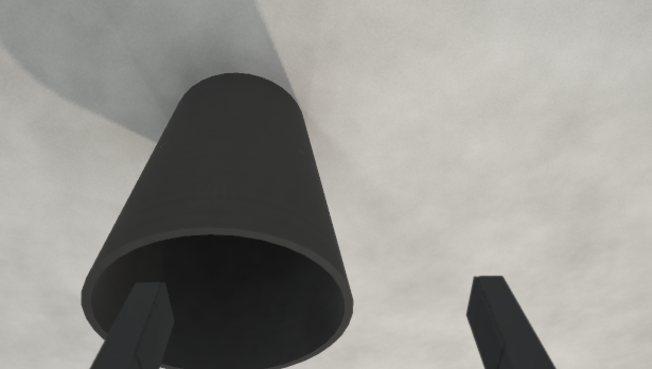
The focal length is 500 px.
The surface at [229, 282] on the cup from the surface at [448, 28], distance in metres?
0.148 metres

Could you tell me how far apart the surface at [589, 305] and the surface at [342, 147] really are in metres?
0.256 metres

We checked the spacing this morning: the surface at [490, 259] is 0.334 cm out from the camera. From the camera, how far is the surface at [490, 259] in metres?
It looks closer to 0.334 metres, so I'd double-check that 0.334 cm.

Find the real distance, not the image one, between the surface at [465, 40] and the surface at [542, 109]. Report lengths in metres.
0.06 metres

